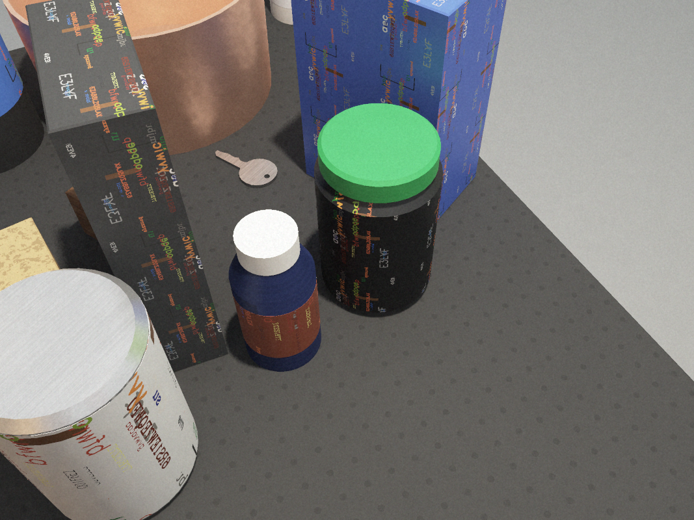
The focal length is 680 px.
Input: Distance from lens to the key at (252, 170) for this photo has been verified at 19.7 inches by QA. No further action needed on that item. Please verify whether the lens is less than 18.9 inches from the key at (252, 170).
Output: No.
